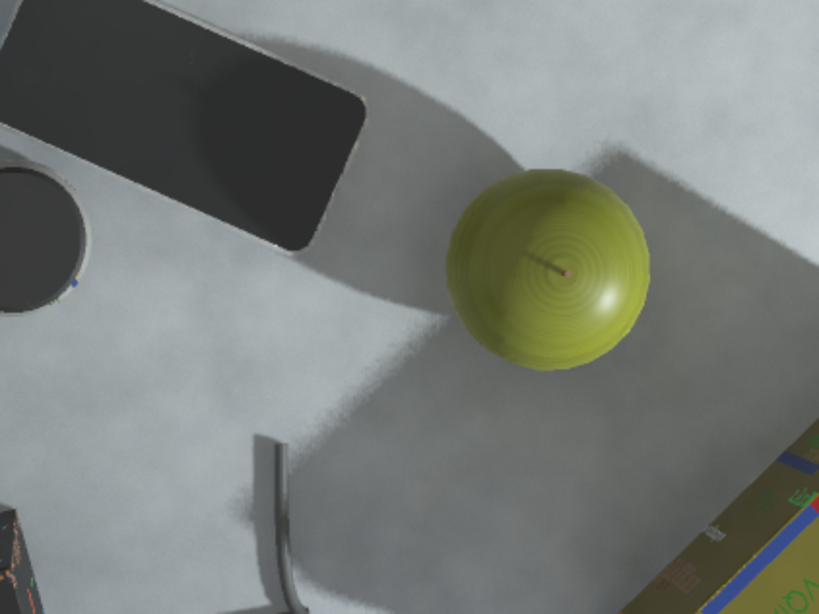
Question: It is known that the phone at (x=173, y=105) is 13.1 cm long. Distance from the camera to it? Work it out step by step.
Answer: Physical span ≈ 13.1 cm, as given
Endpoints: (5, 31), (340, 181)
Apparent span = sqrt((340 - 5)^2 + (181 - 31)^2) = 367 px
Focal length ≈ 2910 px
Distance from the camera = focal length * physical span / apparent span = 2910 * 13.1 / 367 = 103.9 cm
